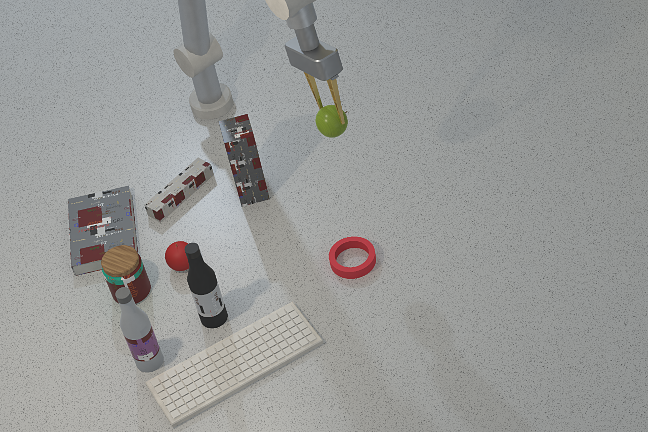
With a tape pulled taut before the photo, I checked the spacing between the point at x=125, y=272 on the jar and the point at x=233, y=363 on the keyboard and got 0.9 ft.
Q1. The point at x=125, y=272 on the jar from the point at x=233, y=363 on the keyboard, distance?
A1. 0.9 ft

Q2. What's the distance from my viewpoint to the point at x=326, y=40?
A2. around 9.8 ft

